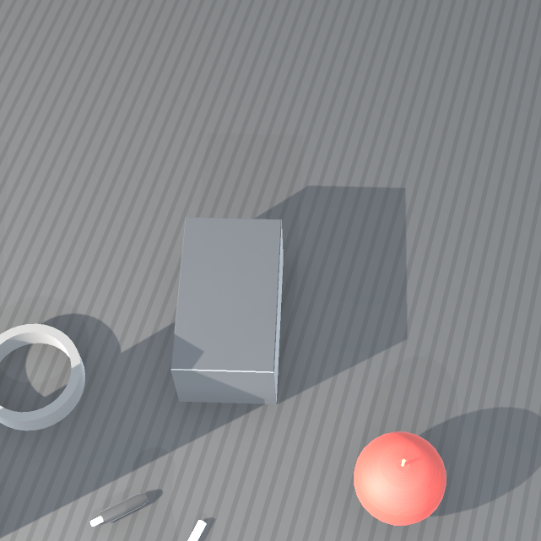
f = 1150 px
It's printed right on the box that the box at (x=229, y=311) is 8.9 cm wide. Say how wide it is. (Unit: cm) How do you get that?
Physical size ≈ 8.9 cm (from the question)
There's nothing to calculate: the width is 8.9 cm.
